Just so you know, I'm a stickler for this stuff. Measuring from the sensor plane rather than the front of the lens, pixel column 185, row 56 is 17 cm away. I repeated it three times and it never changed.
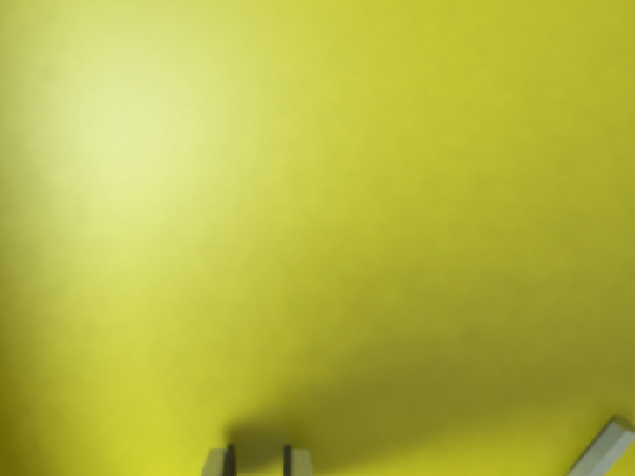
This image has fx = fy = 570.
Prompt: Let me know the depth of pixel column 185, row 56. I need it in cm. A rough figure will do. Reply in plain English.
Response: You said it's 17 cm.

